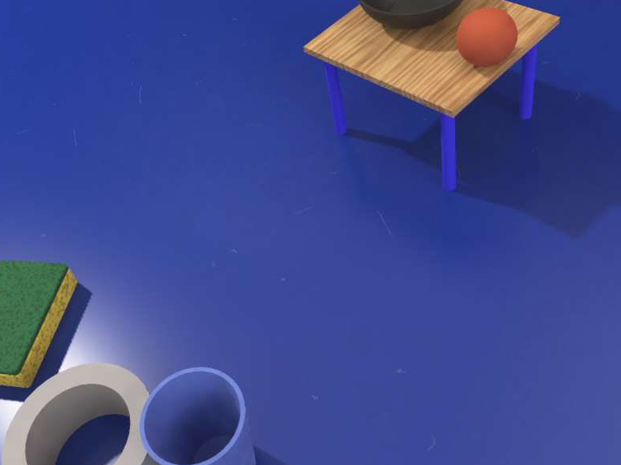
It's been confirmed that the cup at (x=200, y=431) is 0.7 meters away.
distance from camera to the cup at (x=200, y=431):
0.7 meters
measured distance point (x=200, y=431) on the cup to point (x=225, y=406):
0.05 meters
